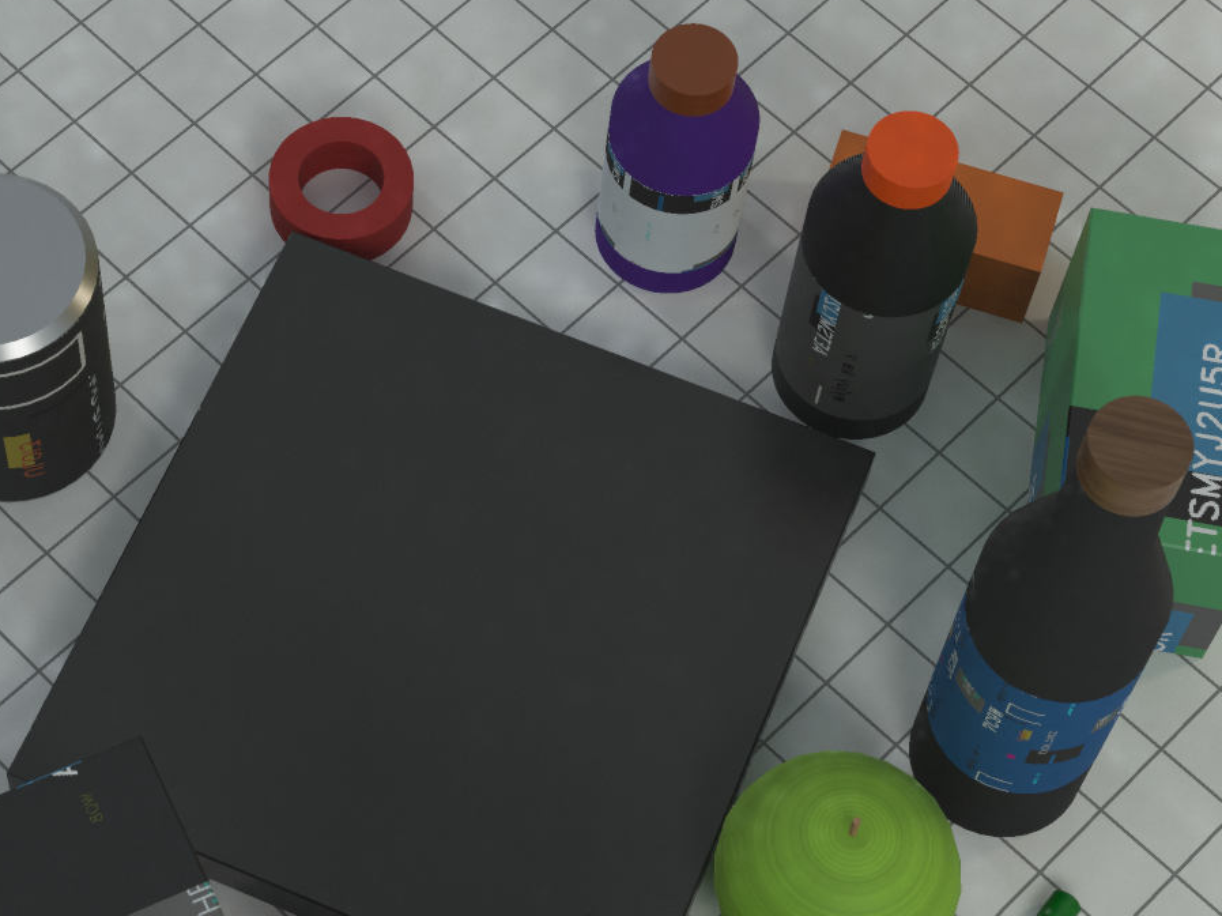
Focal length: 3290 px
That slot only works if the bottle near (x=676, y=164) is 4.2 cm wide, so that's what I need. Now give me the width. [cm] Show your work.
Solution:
Depth ≈ 116.1 cm
Edge pixels: (606, 148), (750, 168)
Size in the image = √((750 − 606)² + (168 − 148)²) = 145 px
Actual size = depth × size in the image ÷ focal length = 116.1 × 145 ÷ 3290 = 5.1 cm
